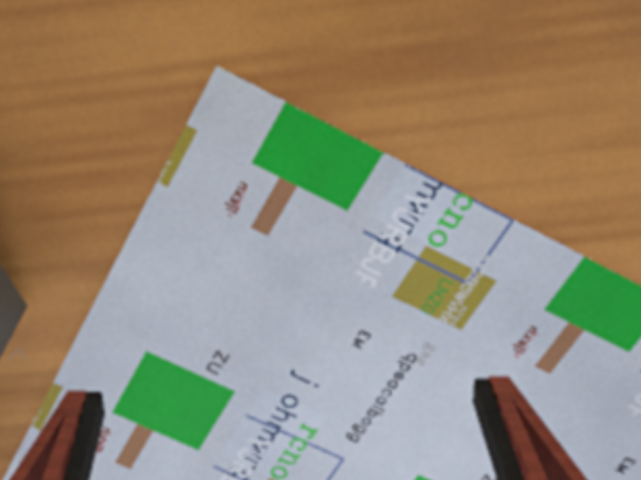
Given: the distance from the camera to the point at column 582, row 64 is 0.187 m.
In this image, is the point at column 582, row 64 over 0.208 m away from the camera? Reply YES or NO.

NO

